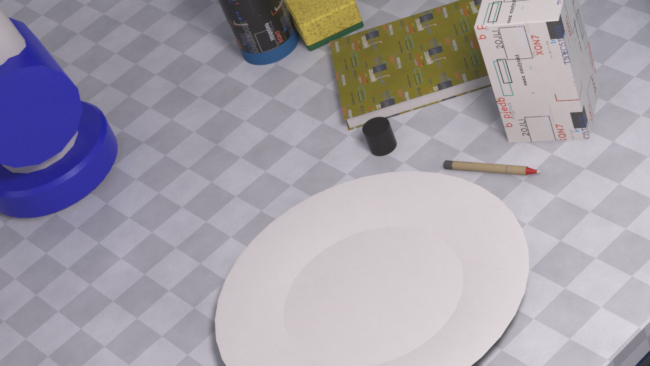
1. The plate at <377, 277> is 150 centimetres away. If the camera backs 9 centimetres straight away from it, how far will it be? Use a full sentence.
That comes to 159 centimetres.
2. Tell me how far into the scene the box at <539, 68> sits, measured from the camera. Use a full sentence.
Measured from the camera, the box at <539, 68> is 151 centimetres away.
